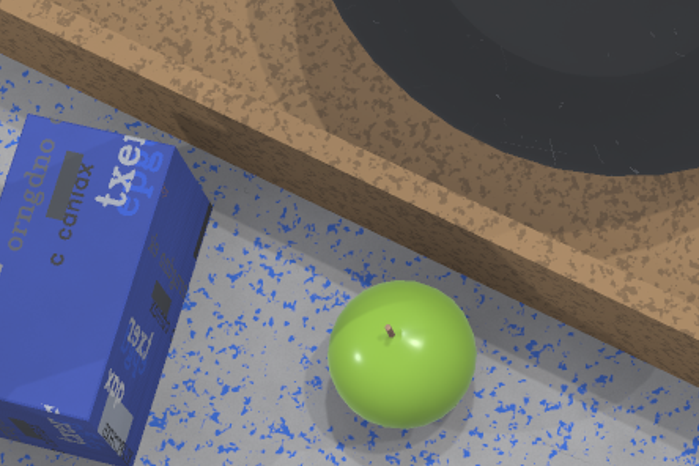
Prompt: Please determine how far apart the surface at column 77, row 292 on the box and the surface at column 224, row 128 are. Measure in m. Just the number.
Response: 0.09

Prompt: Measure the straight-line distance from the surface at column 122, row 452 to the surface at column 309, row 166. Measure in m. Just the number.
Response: 0.14

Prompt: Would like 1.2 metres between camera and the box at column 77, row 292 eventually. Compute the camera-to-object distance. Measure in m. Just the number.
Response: 1.32

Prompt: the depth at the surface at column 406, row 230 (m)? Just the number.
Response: 1.36

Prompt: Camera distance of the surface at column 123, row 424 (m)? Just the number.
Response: 1.35

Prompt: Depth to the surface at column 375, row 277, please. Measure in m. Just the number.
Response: 1.38

